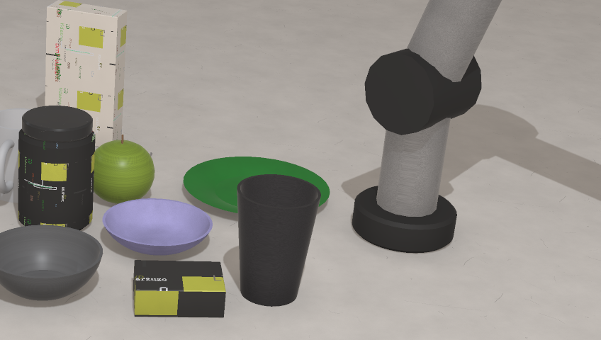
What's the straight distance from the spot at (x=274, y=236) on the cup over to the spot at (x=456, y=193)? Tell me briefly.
It's about 420 mm.
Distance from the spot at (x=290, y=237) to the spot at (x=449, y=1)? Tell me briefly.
Roughly 299 mm in a straight line.
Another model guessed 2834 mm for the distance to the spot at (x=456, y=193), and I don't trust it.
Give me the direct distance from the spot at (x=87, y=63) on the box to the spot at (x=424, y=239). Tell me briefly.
About 482 mm.
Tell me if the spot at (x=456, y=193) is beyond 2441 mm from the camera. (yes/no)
No.
